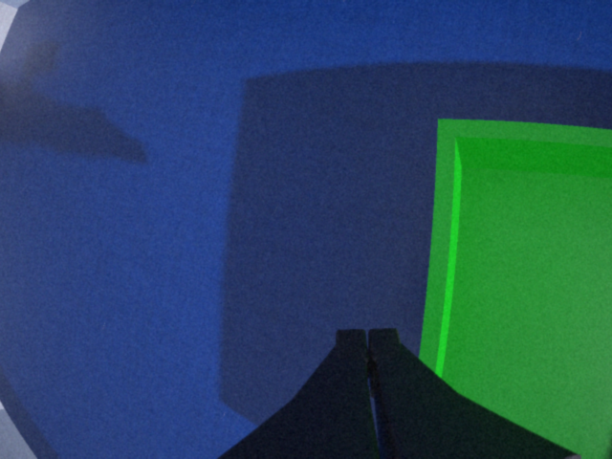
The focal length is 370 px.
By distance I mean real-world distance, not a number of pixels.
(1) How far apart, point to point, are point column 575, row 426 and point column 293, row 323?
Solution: ~19.3 centimetres
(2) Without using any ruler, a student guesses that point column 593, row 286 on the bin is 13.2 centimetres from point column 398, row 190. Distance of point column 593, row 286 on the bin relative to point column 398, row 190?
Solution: ~12.9 centimetres
